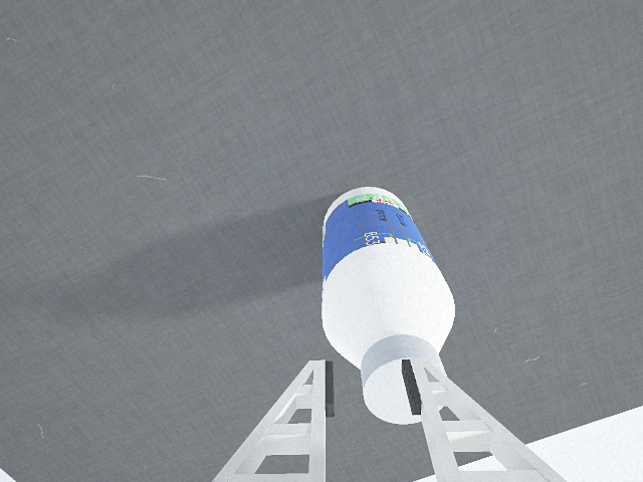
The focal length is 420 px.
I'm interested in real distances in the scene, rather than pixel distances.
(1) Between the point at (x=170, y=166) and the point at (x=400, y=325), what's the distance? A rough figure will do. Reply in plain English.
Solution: That's roughly 0.19 m.
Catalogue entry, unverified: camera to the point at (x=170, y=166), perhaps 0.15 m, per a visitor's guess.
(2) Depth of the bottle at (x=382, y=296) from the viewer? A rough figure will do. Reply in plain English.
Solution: 0.17 m from the camera.
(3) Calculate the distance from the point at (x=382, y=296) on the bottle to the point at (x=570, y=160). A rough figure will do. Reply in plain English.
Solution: Close to 0.18 m.
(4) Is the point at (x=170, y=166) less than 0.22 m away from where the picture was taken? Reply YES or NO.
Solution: NO
